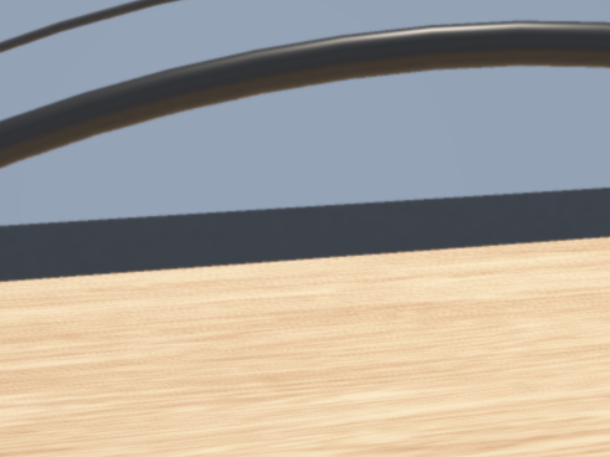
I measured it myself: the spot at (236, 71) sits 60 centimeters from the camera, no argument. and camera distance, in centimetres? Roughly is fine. 60
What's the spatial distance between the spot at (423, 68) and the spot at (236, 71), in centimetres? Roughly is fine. 6
